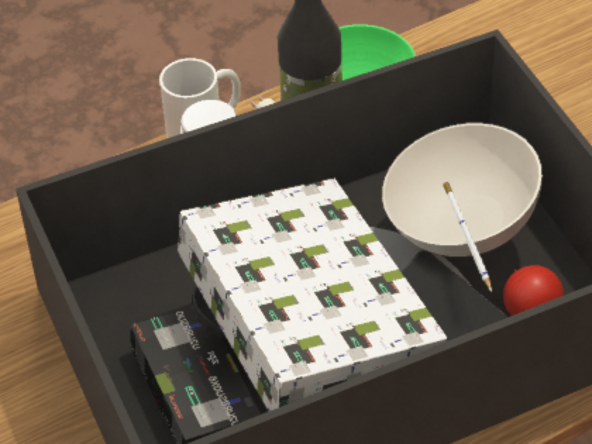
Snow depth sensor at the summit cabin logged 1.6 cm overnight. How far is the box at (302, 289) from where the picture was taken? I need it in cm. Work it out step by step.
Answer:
Physical size ~ 19.8 cm
Edge pixels: (221, 329), (377, 240)
Size in the image = sqrt((377 - 221)**2 + (329 - 240)**2) = 180 px
Focal length ~ 1690 px
Distance = focal length * physical size / size in the image = 1690 * 19.8 / 180 = 185.9 cm
